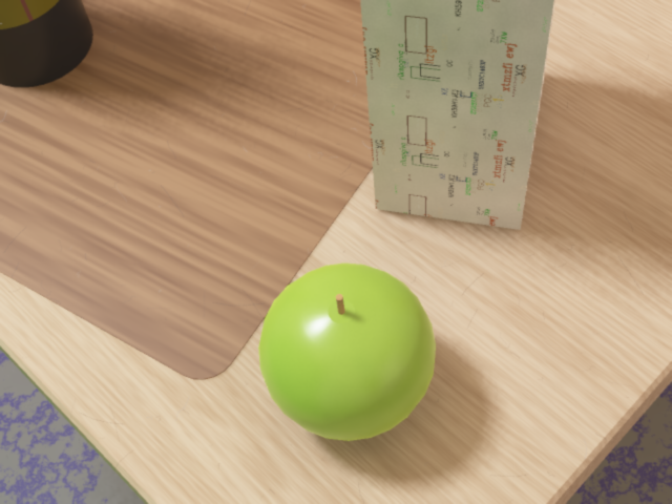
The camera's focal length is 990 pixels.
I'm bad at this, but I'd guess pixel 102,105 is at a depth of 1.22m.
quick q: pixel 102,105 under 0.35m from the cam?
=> no
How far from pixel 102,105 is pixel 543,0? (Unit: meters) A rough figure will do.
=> 0.25m
